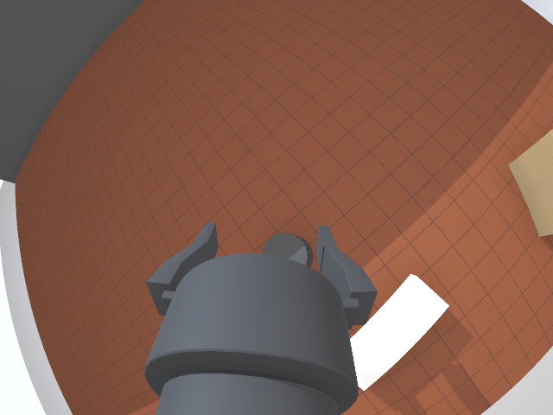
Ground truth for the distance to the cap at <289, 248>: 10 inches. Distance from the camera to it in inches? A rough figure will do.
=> 10 inches.
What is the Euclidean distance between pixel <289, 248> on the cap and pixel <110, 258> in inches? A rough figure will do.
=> 12 inches.
